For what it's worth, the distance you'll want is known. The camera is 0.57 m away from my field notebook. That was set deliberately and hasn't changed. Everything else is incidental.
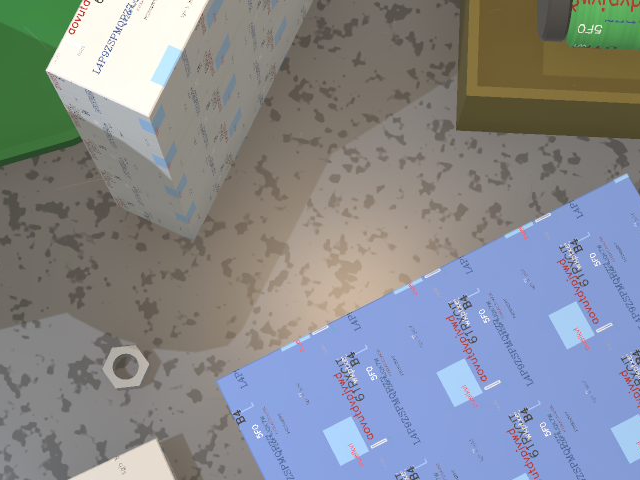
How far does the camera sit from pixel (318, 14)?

1.05 m

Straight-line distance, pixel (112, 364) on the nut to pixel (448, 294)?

0.21 m

